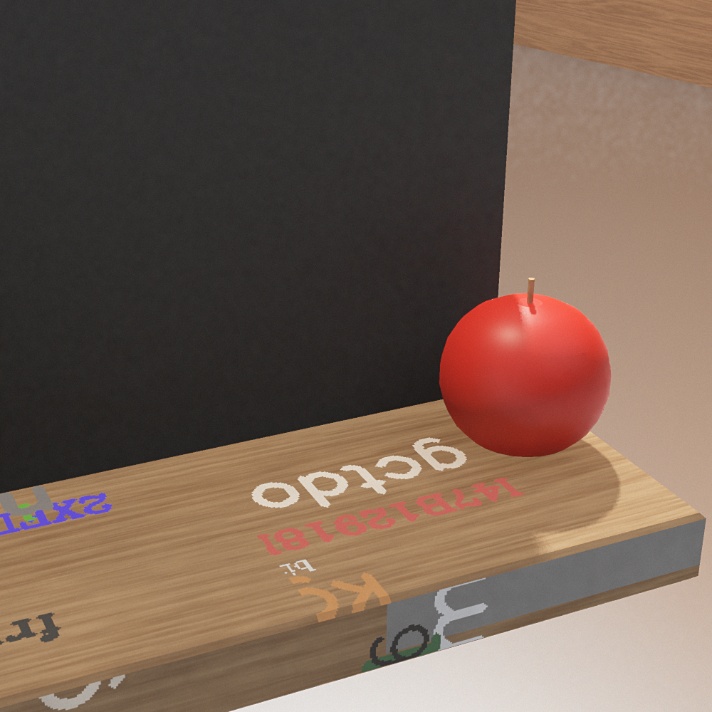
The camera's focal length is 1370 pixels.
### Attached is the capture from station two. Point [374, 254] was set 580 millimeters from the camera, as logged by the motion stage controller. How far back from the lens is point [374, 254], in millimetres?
580

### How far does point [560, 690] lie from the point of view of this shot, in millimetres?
1421

